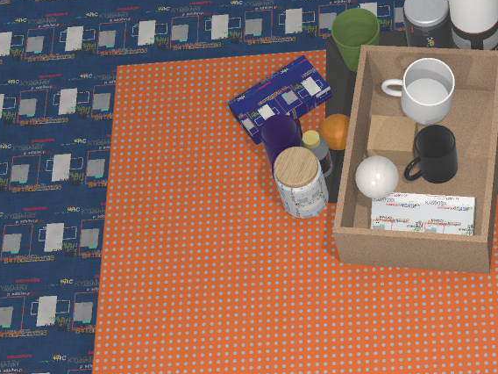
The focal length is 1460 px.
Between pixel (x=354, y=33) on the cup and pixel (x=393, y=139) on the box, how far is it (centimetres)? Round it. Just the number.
26
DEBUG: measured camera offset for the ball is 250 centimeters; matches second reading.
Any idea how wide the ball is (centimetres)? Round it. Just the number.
7
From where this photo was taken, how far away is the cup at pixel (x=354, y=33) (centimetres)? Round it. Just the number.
278
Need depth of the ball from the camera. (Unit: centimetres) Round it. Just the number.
250
